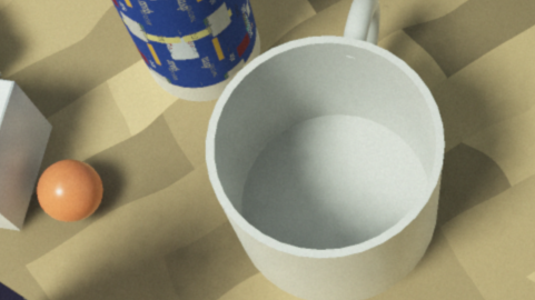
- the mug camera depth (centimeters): 46.4
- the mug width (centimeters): 8.9
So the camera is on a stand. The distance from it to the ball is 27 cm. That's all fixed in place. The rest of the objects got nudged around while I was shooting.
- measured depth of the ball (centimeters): 27
